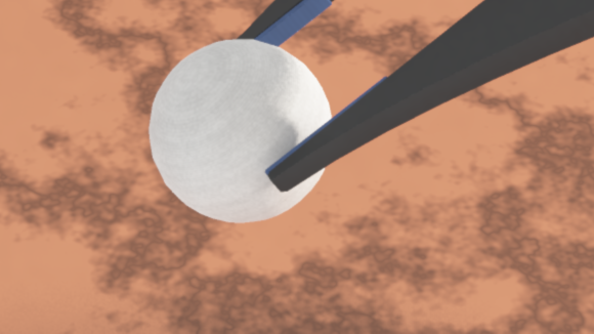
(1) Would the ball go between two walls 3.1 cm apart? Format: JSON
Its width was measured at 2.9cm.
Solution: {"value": true}
